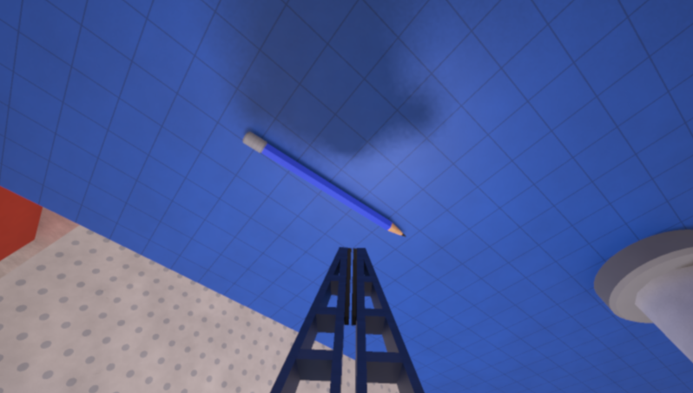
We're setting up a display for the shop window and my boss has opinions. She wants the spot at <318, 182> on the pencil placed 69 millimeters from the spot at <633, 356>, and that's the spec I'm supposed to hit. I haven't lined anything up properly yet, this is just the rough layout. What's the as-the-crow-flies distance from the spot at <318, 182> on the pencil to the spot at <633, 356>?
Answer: Roughly 399 millimeters
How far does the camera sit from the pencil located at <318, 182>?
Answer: Roughly 180 millimeters
